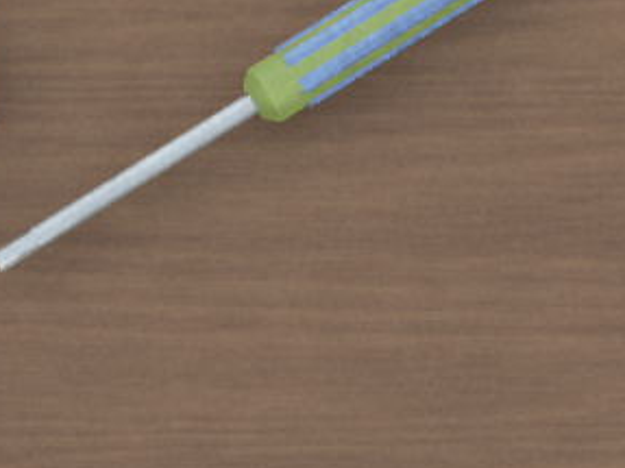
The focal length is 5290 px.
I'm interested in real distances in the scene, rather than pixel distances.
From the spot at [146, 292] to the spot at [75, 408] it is 29 millimetres.
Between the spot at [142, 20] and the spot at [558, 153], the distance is 95 millimetres.
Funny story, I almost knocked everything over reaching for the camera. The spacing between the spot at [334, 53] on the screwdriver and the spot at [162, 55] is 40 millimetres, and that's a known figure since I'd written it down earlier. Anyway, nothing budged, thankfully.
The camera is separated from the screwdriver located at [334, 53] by 1130 millimetres.
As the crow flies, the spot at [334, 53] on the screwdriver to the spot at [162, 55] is 40 millimetres.
